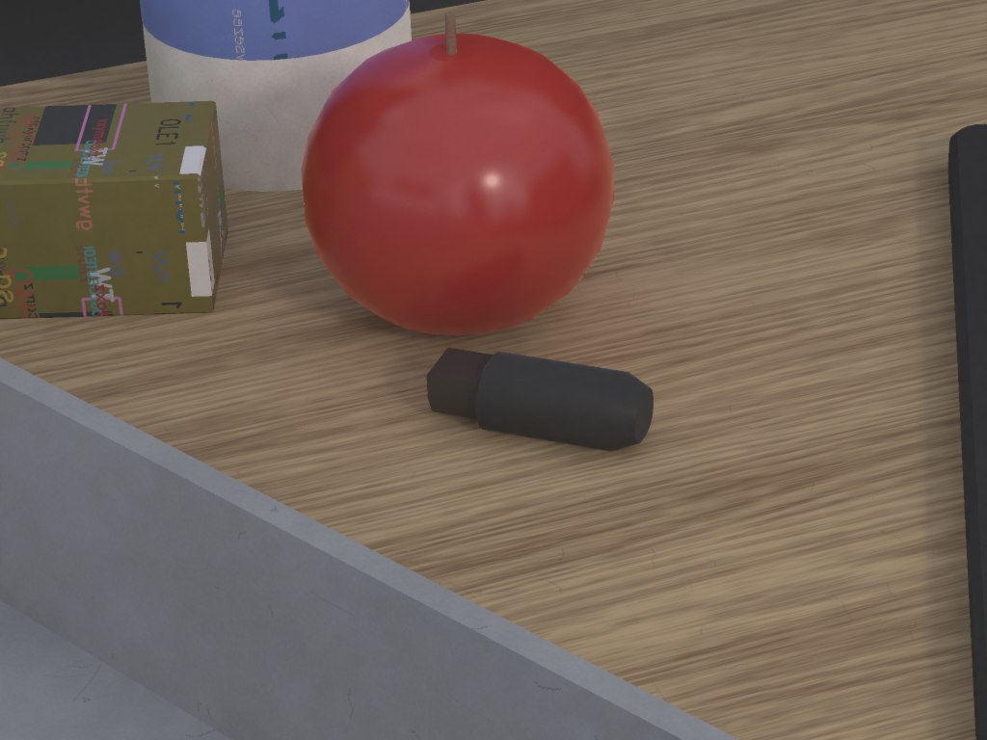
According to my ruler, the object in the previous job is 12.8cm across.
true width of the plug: 1.9cm
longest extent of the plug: 5.4cm
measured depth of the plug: 63.1cm
